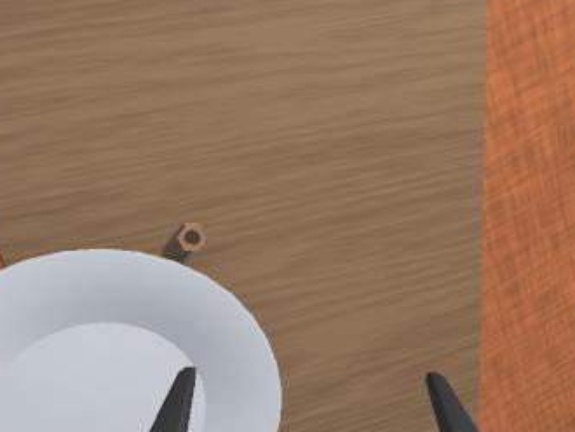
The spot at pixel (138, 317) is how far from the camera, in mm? About 352 mm.
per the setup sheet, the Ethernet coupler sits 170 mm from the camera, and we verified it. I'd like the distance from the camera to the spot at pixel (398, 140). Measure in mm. About 393 mm.
